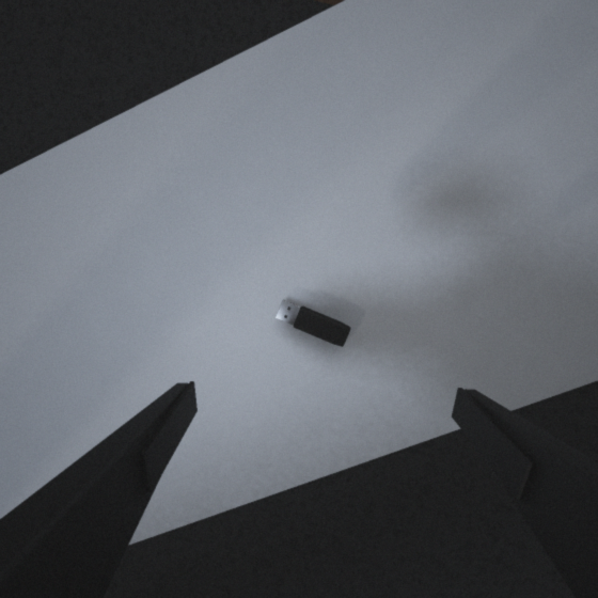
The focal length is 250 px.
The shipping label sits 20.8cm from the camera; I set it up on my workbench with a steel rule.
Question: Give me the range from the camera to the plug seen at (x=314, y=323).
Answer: That's 14.9cm.

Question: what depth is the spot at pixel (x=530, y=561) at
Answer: I'd say 15.5cm.

